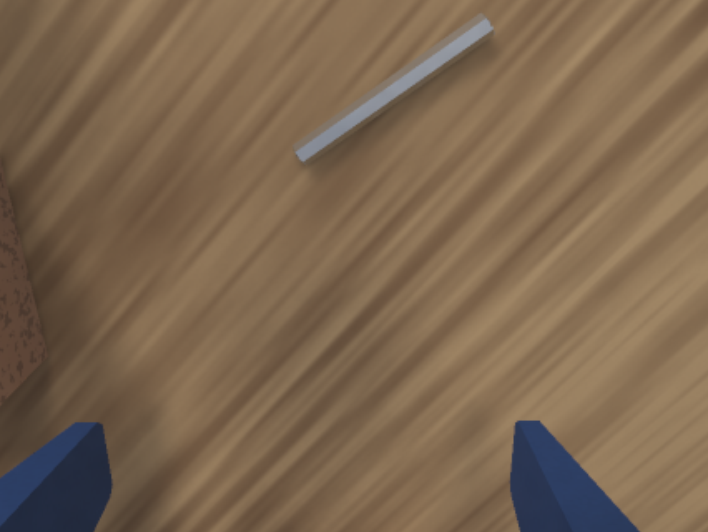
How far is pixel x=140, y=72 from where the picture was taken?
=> around 11.7 cm
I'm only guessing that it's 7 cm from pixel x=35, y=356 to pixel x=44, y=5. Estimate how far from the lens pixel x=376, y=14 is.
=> around 11.3 cm
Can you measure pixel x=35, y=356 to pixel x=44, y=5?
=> around 6.8 cm
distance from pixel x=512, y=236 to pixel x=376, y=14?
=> around 5.1 cm
